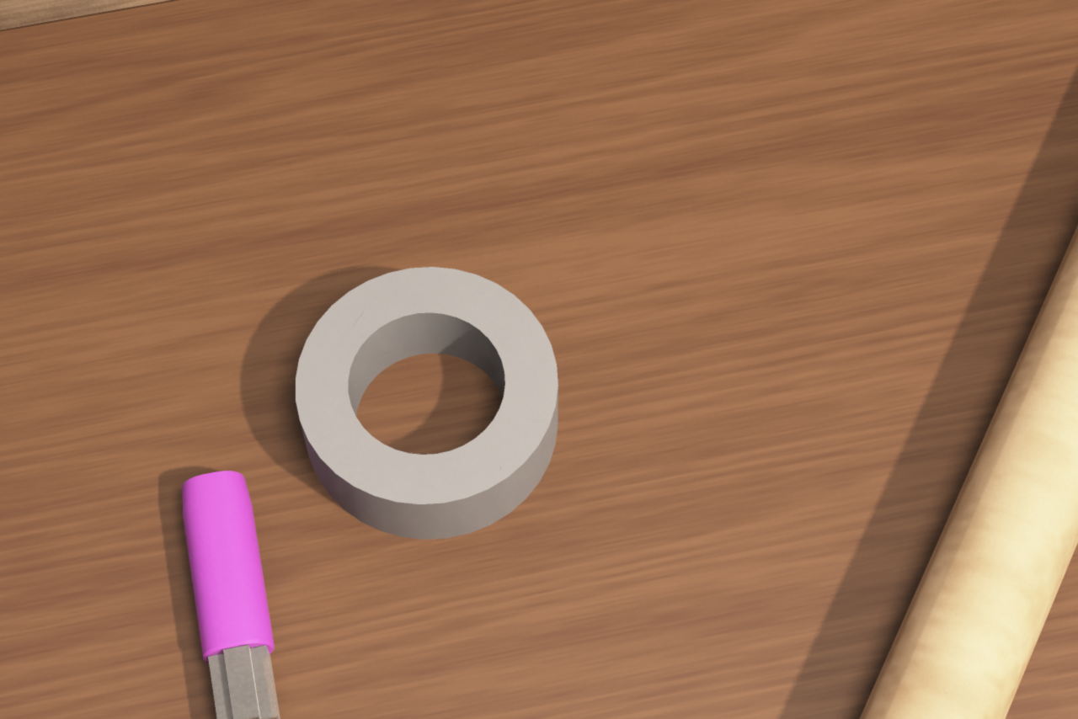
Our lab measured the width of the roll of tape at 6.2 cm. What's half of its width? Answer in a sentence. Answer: Going by the figure you gave, it's 3.1 cm.
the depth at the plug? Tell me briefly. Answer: 51 cm.
